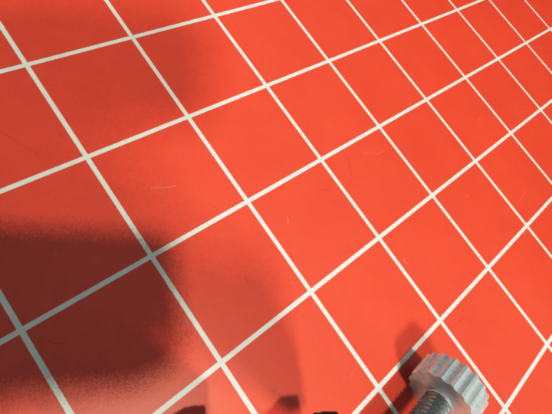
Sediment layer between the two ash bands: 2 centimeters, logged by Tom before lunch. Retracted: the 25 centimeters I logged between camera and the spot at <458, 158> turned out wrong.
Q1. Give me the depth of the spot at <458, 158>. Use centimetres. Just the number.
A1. 21.4

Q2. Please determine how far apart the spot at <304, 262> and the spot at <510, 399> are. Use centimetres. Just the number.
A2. 10.1

